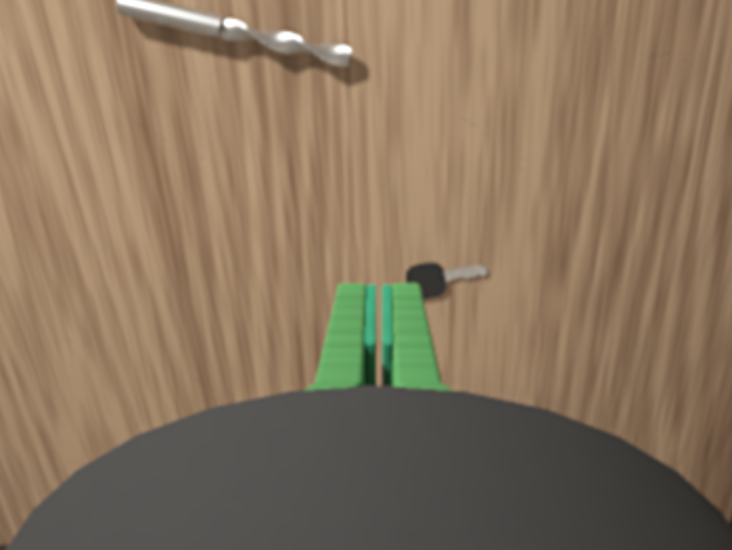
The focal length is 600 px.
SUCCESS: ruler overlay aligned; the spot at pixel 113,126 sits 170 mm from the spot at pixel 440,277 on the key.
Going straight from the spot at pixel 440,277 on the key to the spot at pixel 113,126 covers 170 mm.
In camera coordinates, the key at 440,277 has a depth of 298 mm.
